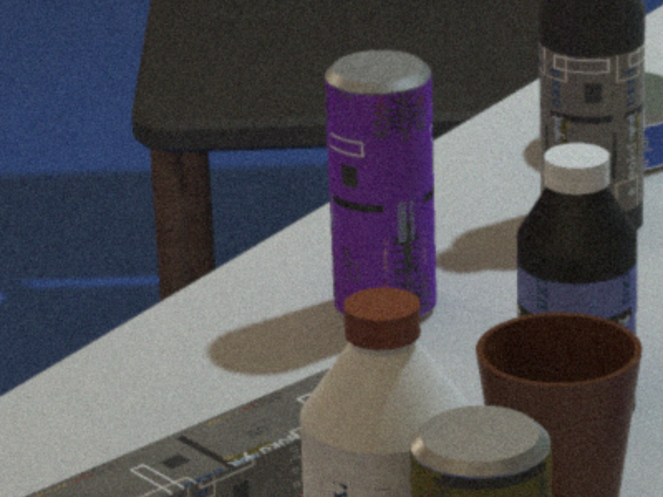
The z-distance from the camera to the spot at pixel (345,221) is 147 cm.
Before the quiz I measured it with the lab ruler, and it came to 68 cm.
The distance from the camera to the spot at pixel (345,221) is 68 cm.
